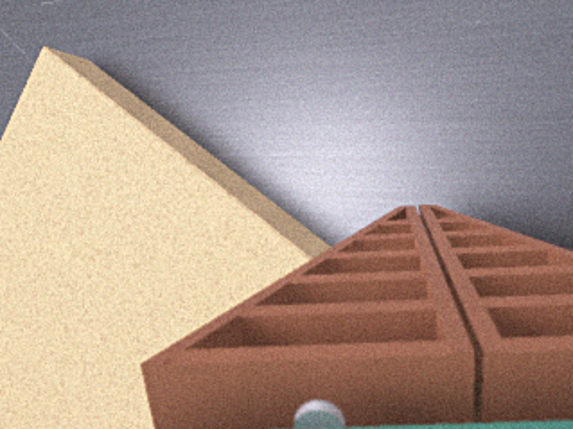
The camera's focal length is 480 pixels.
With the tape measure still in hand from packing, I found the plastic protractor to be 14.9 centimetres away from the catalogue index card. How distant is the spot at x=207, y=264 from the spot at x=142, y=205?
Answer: 3.3 centimetres
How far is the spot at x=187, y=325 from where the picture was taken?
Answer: 16.7 centimetres
